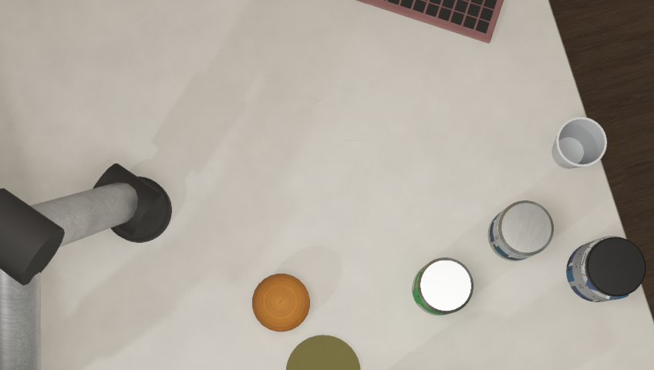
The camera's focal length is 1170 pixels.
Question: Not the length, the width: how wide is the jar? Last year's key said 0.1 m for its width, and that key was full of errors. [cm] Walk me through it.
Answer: Depth ≈ 153.5 cm
Opposite edges: (596, 240), (616, 299)
Apparent size = √((616 - 596)² + (299 - 240)²) = 62 px
Physical size = depth · apparent size / focal length = 153.5 · 62 / 1170 = 8.1 cm
